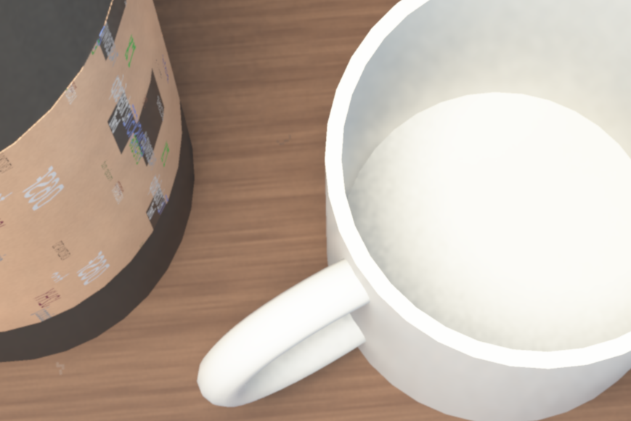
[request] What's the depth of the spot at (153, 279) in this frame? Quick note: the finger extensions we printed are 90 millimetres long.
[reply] 432 millimetres
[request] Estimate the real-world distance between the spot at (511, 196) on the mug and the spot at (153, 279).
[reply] 86 millimetres
